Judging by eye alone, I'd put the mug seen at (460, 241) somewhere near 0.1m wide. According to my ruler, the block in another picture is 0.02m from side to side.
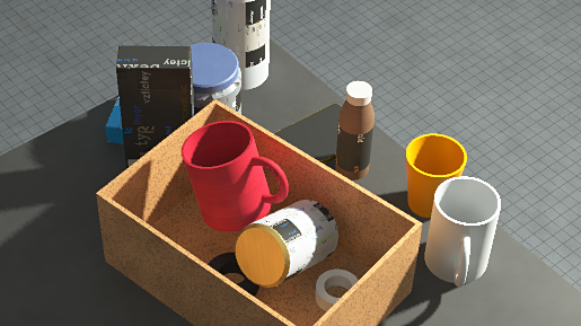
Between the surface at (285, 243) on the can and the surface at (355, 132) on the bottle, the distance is 0.21m.
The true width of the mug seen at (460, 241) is 0.07m.
